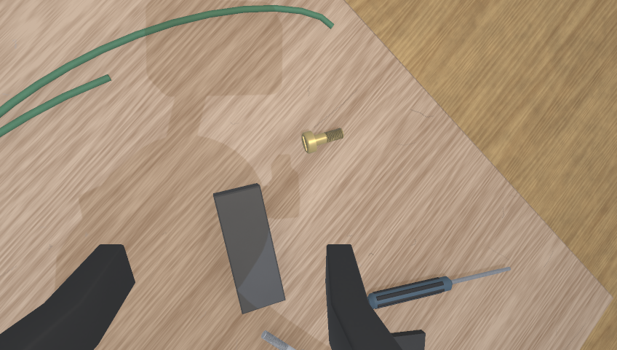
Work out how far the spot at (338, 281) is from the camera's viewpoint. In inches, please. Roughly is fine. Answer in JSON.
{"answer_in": 4}
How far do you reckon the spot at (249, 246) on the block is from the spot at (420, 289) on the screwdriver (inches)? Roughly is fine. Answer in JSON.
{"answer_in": 6}
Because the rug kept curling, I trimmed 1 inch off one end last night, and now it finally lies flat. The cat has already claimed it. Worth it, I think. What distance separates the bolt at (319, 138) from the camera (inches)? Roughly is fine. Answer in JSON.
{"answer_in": 9}
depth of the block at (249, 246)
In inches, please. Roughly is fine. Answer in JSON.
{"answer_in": 9}
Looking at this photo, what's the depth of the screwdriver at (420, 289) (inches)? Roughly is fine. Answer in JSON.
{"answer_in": 11}
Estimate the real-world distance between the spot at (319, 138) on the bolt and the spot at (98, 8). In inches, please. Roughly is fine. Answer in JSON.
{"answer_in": 6}
